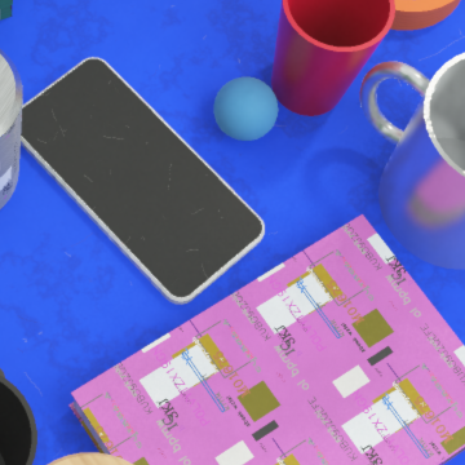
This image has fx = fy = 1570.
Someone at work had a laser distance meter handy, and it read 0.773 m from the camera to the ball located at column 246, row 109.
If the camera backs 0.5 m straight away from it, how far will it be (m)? 1.273 m.
